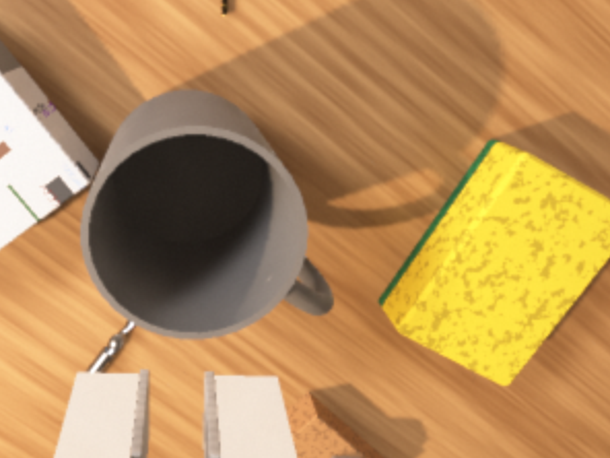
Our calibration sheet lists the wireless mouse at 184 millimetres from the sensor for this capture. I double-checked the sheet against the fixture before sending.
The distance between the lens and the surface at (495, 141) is 341 millimetres.
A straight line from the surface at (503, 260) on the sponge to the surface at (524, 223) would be 21 millimetres long.
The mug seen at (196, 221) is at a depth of 323 millimetres.
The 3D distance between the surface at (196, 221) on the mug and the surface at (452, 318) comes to 139 millimetres.
